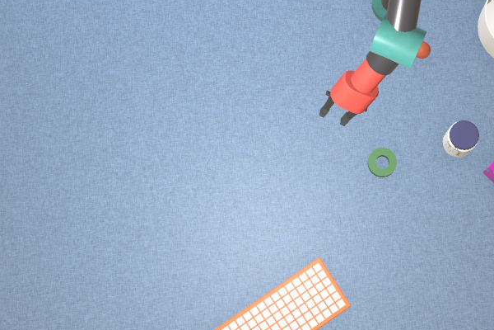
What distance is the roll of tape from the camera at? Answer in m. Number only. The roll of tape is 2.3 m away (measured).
2.3
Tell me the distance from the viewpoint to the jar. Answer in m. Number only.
2.22
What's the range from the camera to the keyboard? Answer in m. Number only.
2.19
